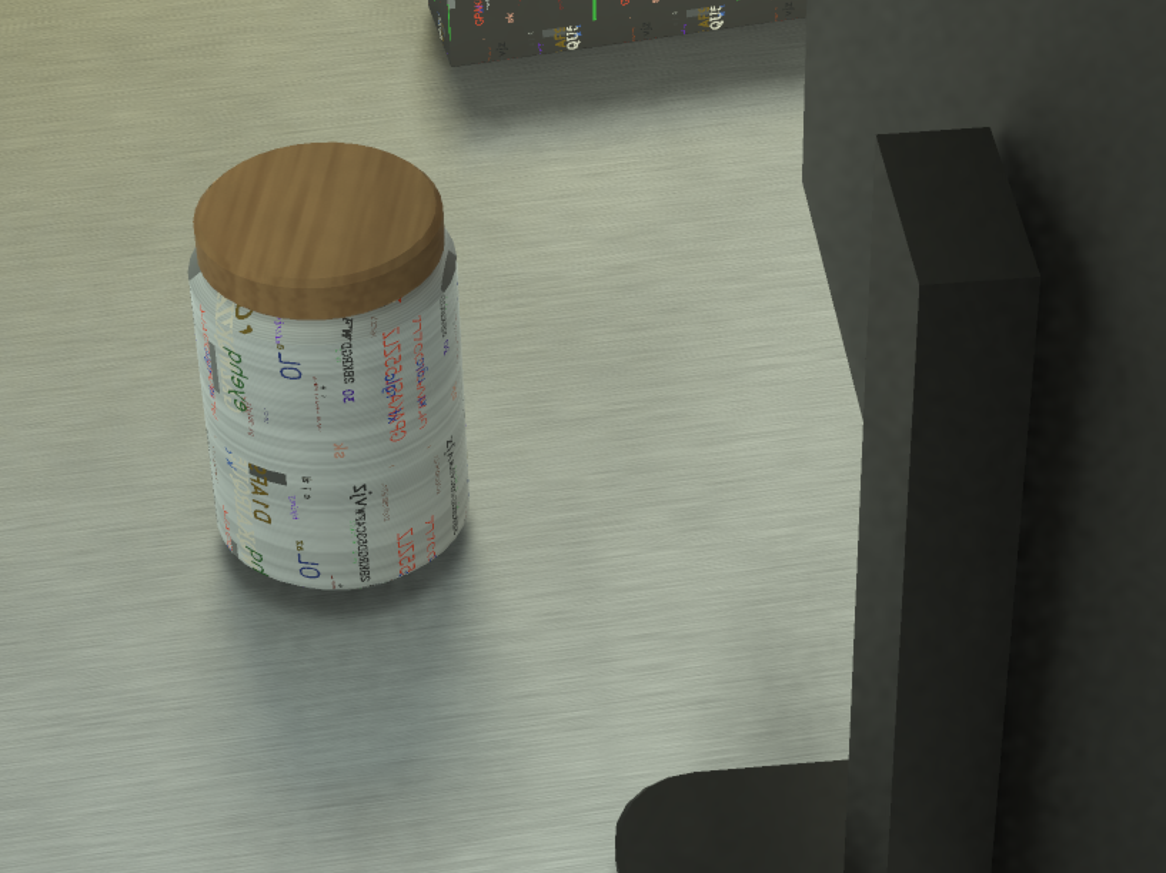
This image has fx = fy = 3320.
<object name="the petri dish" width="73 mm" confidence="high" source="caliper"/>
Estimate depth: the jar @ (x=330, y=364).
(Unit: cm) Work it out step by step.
True size ≈ 7.8 cm
Edge pixels: (200, 380), (461, 351)
Apparent size = sqrt((461 - 200)^2 + (380 - 351)^2) = 263 px
Distance from the camera = focal length * true size / apparent size = 3320 * 7.8 / 263 = 98.5 cm
